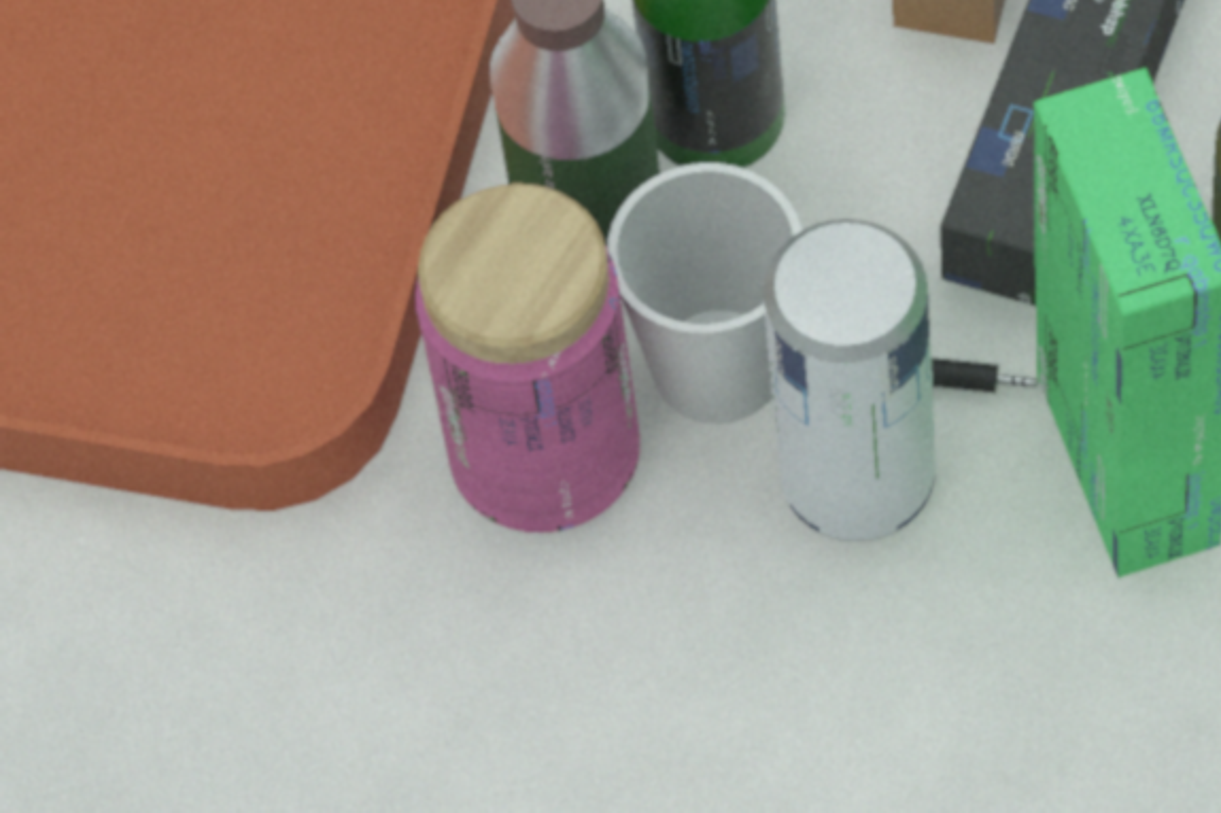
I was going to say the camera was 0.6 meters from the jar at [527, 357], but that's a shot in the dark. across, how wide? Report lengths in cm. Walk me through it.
Distance ≈ 173.9 cm
Edges: (432, 377), (624, 339)
Span in the image = √((624 − 432)² + (377 − 339)²) = 196 px
Focal length ≈ 5340 px
True span = distance × span in the image ÷ focal length = 173.9 × 196 ÷ 5340 = 6.4 cm
